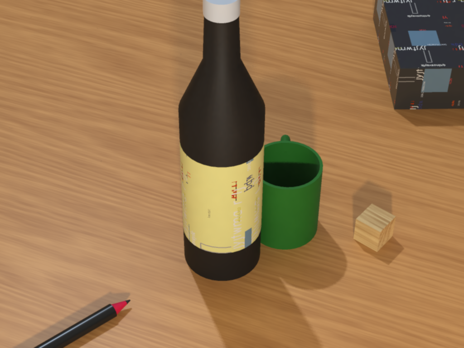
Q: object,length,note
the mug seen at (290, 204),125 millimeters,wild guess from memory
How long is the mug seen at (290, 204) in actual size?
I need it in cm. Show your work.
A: Distance ≈ 97.1 cm
Edge pixels: (290, 248), (294, 141)
Size in pixels = √((294 - 290)² + (248 - 141)²) = 107 px
Focal length ≈ 970 px
Real size = distance · size in pixels / focal length = 97.1 · 107 / 970 = 10.7 cm
